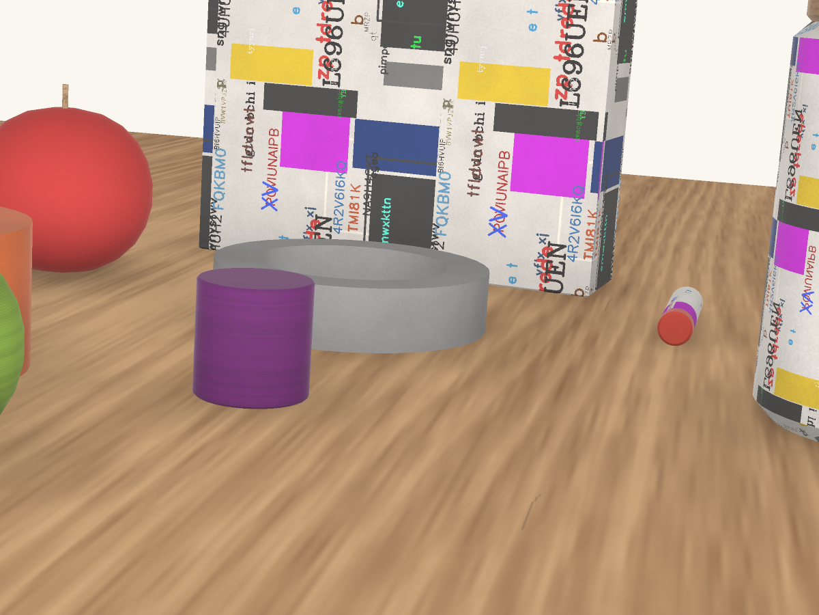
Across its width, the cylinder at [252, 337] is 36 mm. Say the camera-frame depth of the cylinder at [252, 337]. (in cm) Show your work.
Physical size = 3.6 cm, as given
Opposite edges: (195, 335), (311, 341)
Apparent size = sqrt((311 - 195)^2 + (341 - 335)^2) = 116 px
Focal length ≈ 1520 px
Distance from the camera = focal length * physical size / apparent size = 1520 * 3.6 / 116 = 47.2 cm
